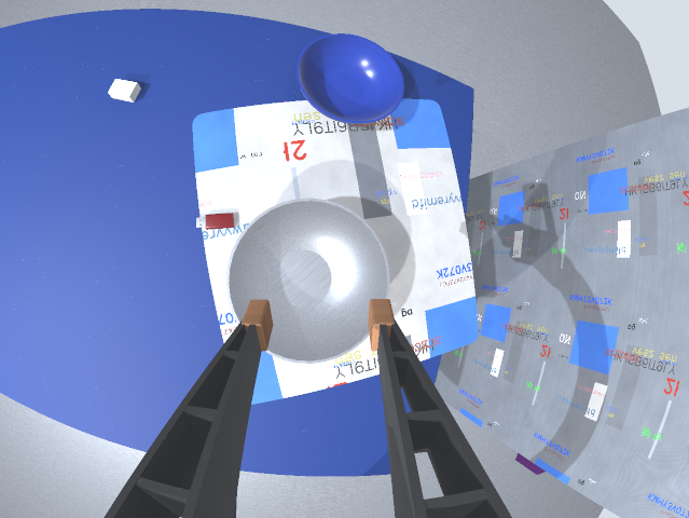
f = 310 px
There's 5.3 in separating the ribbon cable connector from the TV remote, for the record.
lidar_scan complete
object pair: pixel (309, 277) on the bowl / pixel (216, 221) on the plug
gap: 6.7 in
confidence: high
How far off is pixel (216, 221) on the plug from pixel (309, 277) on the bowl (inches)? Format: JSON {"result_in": 6.7}
